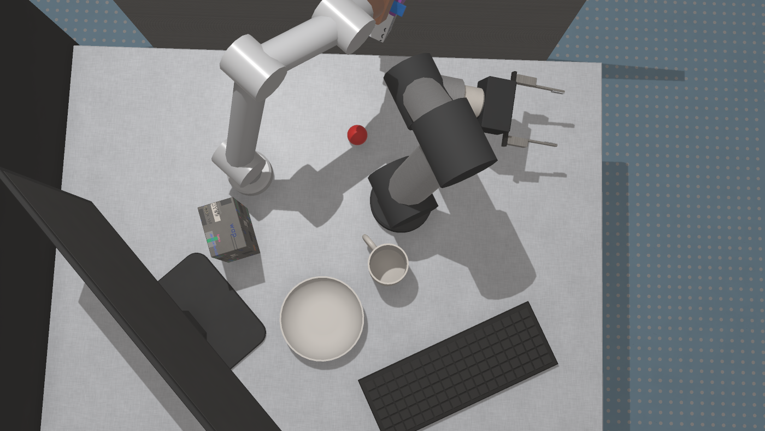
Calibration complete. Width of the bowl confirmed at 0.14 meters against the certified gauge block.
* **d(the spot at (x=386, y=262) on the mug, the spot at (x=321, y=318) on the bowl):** 0.15 meters
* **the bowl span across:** 0.14 meters
